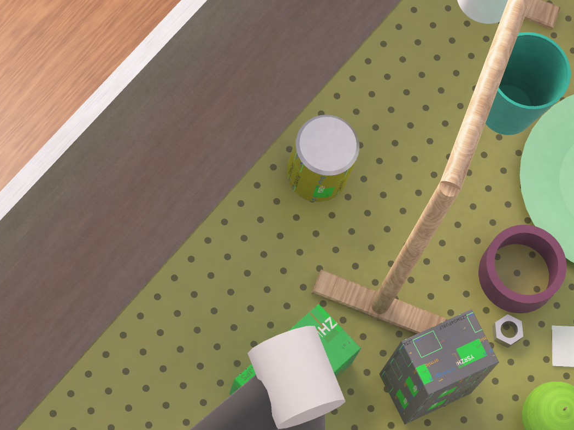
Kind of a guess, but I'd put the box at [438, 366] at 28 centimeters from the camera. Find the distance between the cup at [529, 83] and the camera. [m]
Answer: around 2.12 m
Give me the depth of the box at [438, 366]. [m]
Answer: around 2.2 m
